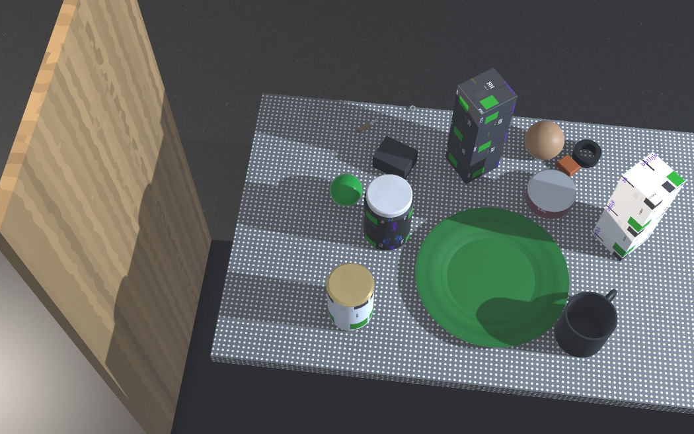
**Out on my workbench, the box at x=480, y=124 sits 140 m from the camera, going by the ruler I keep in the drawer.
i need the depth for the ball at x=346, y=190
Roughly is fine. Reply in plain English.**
Looks like 149 centimeters.

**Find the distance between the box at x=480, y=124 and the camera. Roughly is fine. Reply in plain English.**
Roughly 139 centimeters. The 140 m figure must have the wrong number or unit.

